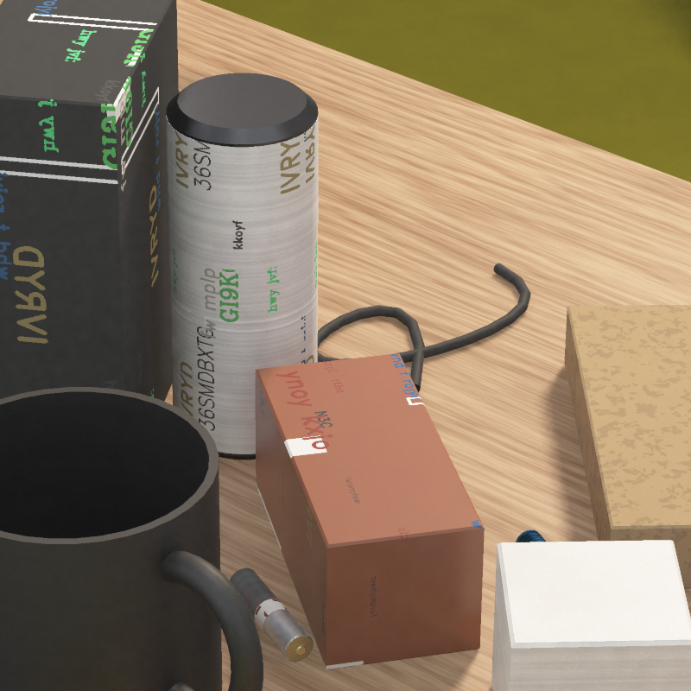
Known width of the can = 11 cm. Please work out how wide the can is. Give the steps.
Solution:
Actual span ≈ 11.0 cm (your figure)
No estimate is needed, so the answer is 11.0 cm.
